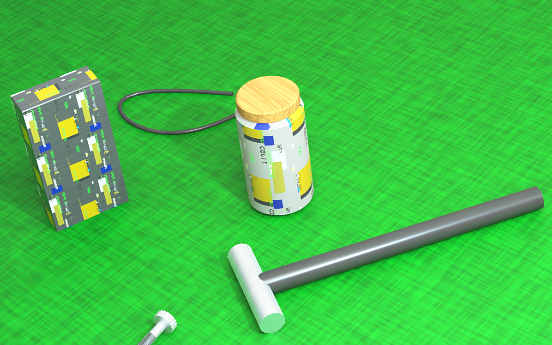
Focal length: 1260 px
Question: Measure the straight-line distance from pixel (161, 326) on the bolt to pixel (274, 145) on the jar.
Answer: about 22 centimetres

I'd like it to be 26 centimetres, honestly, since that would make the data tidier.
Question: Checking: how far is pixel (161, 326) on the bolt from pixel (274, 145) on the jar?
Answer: about 22 centimetres

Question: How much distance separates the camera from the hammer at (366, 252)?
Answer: about 130 centimetres

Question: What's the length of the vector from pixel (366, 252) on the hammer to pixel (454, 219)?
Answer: about 10 centimetres

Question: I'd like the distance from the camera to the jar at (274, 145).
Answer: about 132 centimetres

